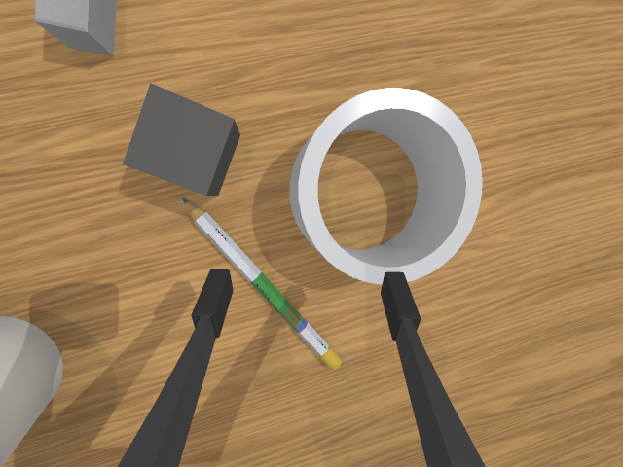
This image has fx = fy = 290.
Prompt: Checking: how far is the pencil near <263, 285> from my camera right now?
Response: About 178 millimetres from the camera.

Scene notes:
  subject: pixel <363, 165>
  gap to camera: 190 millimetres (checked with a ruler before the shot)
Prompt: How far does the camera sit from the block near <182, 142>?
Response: That's 136 millimetres.

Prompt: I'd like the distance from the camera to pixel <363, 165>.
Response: The stated value is 190 millimetres.

